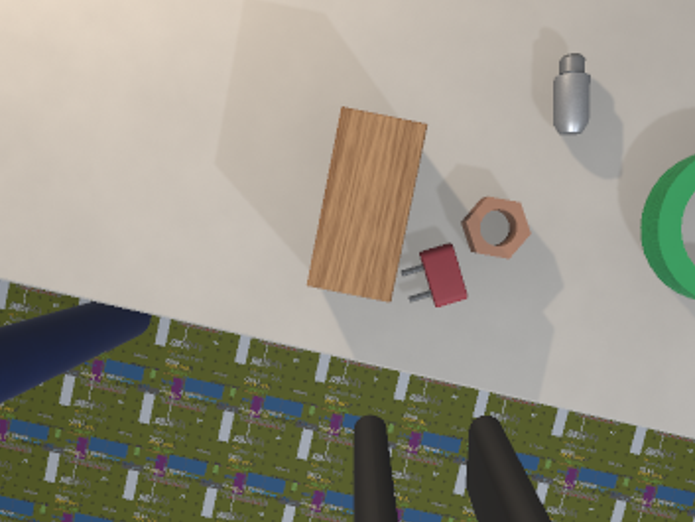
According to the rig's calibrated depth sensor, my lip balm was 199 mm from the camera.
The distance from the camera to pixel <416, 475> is 1133 mm.
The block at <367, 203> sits 334 mm from the camera.
